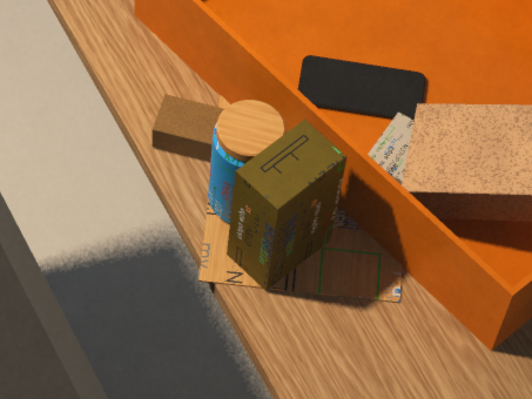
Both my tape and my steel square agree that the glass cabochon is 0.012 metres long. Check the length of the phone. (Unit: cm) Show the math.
Depth ≈ 211.9 cm
Edges: (300, 79), (423, 98)
Size in pixels = sqrt((423 - 300)^2 + (98 - 79)^2) = 124 px
Focal length ≈ 1810 px
Actual size = depth * size in pixels / focal length = 211.9 * 124 / 1810 = 14.5 cm
